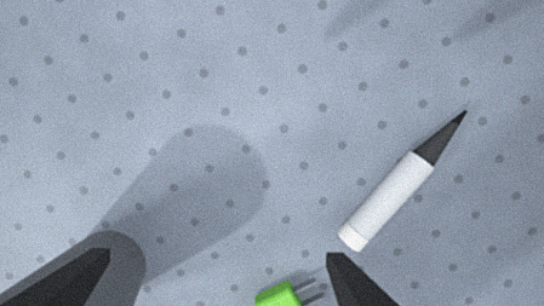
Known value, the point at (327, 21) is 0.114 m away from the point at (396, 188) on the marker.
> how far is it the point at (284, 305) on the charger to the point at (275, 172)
about 0.091 m
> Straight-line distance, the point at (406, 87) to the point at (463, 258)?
about 0.127 m
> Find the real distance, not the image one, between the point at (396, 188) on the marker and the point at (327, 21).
0.114 m
